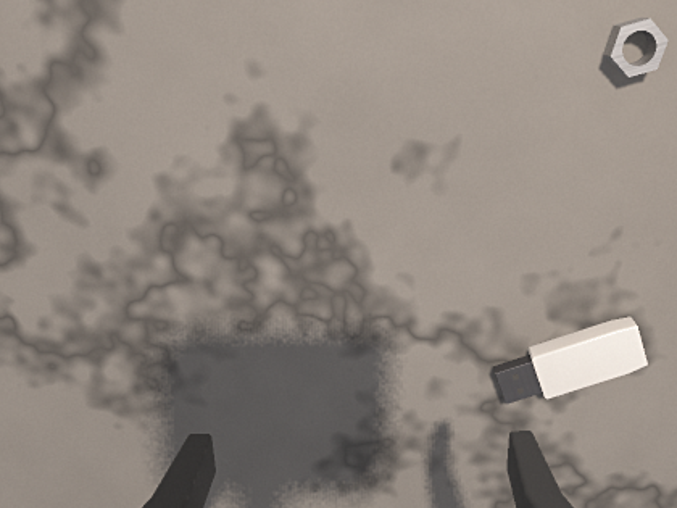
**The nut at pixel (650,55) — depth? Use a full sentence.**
Along the camera's viewing axis, the nut at pixel (650,55) is 17 cm out.

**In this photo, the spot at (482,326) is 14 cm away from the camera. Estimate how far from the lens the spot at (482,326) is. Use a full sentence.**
The distance from the camera to the spot at (482,326) is 14 cm.

